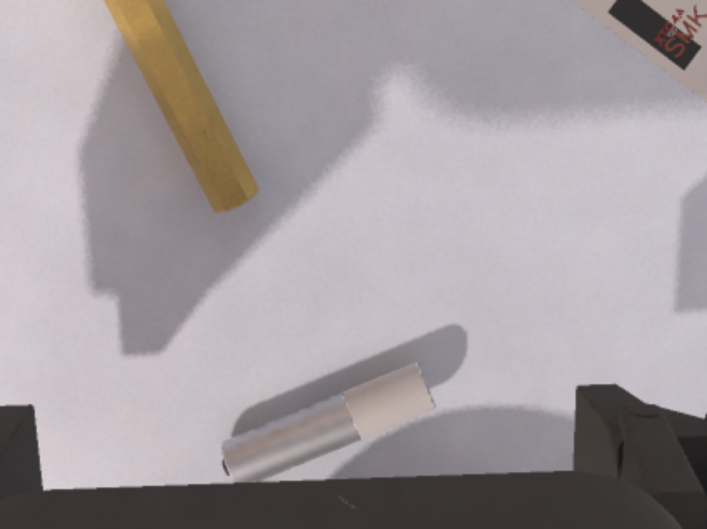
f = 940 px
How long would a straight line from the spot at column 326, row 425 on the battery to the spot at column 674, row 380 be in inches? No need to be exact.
3 inches.
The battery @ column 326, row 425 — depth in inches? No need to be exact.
7 inches.
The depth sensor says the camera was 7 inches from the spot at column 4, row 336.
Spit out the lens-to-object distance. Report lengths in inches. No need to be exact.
7 inches.
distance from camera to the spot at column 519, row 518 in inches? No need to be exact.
4 inches.
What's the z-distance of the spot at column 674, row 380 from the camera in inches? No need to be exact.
8 inches.
